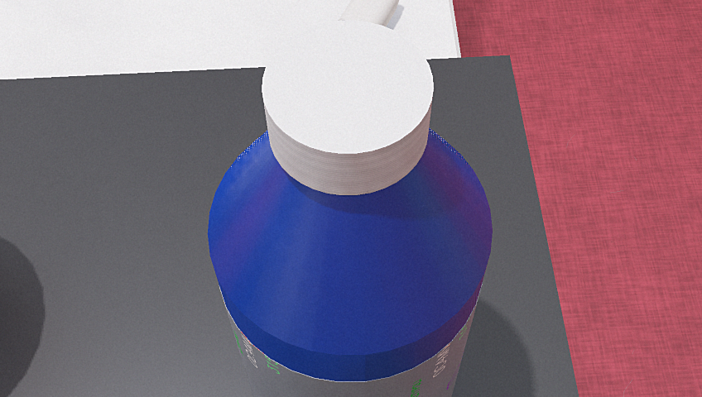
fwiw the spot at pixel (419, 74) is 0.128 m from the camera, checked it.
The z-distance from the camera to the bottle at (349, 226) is 0.136 m.
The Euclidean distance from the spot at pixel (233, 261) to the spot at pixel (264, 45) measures 0.172 m.
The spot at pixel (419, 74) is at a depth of 0.128 m.
